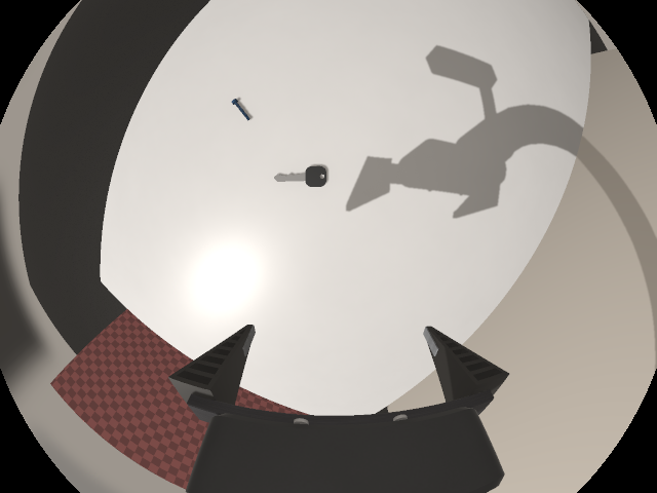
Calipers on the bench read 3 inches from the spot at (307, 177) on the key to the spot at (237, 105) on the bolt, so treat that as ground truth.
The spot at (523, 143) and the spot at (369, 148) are 6 inches apart.
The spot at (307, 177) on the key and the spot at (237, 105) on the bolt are 3 inches apart.
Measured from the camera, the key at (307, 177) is 6 inches away.
